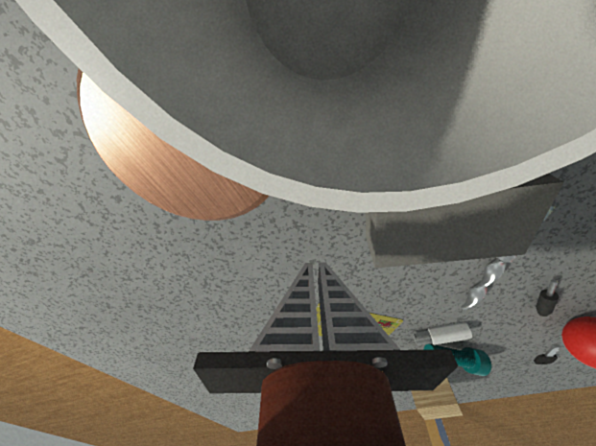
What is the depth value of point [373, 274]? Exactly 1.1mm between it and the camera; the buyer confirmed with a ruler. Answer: That 1.1mm doesn't fit this picture. I'd estimate 198mm.
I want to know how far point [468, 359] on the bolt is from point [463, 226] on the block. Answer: About 198mm.
